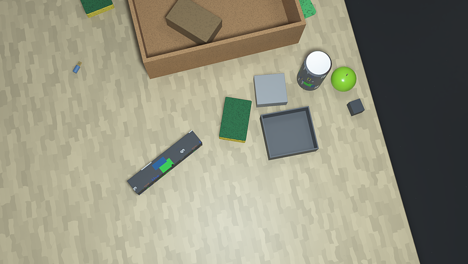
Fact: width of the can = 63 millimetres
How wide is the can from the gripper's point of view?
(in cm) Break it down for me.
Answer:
Real size = 6.3 cm, as given
No estimate is needed, so the answer is 6.3 cm.
